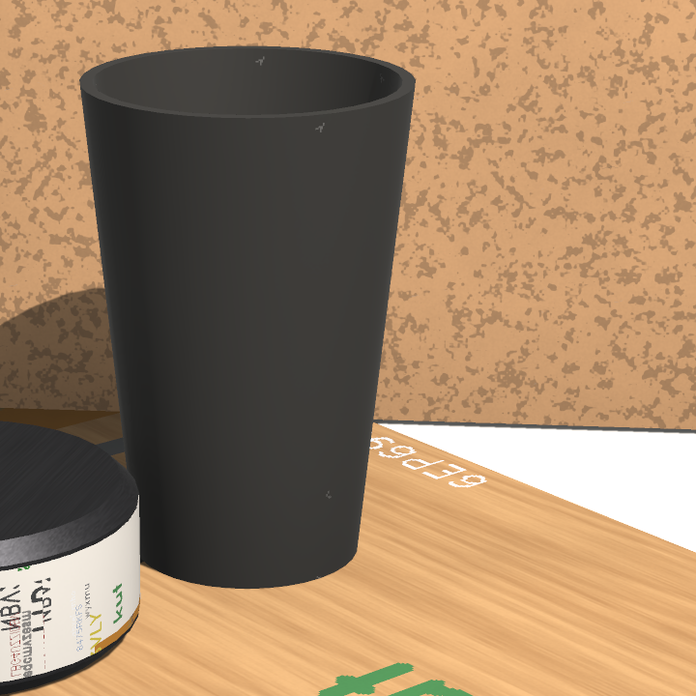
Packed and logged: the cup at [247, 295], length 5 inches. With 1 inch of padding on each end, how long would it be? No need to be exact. 7 inches
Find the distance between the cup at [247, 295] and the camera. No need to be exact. About 21 inches
